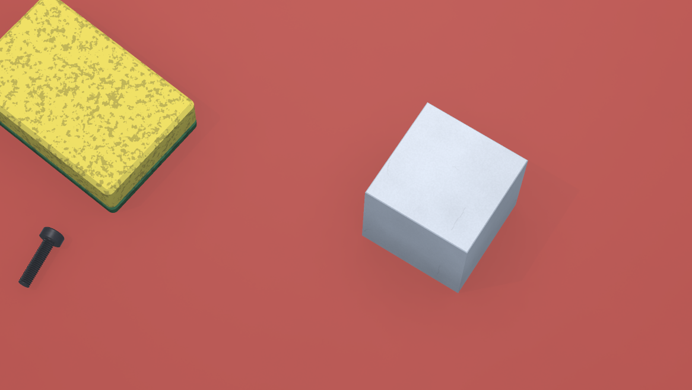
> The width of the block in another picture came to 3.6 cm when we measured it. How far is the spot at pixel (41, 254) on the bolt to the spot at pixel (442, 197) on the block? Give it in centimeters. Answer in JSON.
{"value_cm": 19.4}
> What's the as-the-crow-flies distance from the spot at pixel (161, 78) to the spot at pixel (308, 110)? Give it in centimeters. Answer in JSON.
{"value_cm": 7.6}
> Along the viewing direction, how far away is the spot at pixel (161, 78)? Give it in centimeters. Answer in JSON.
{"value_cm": 85.4}
